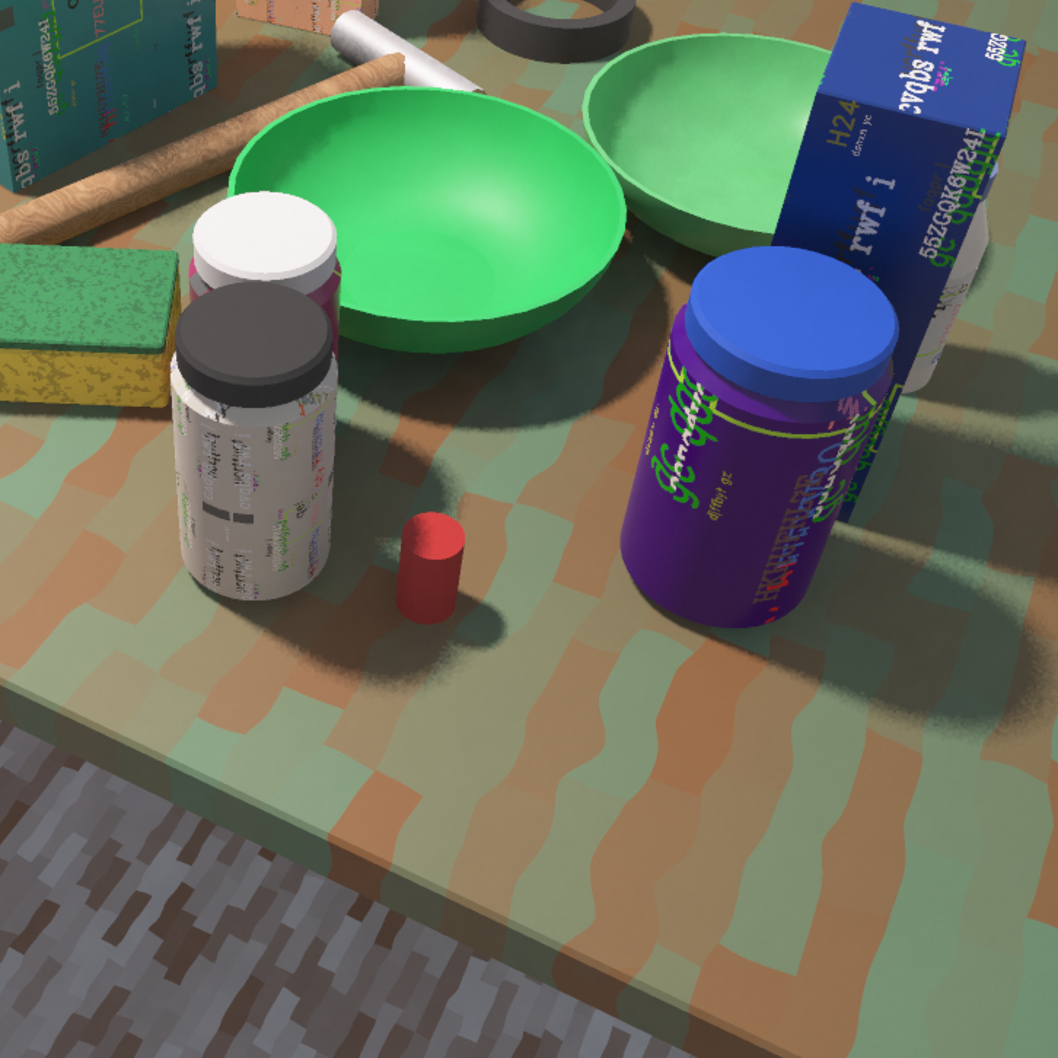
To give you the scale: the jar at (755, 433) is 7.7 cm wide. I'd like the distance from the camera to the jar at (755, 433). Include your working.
Actual size ≈ 7.7 cm (your figure)
Endpoints: (655, 396), (852, 475)
Size in the image = √((852 - 655)² + (475 - 396)²) = 212 px
Focal length ≈ 1500 px
Depth = focal length · actual size / size in the image = 1500 · 7.7 / 212 = 54.5 cm
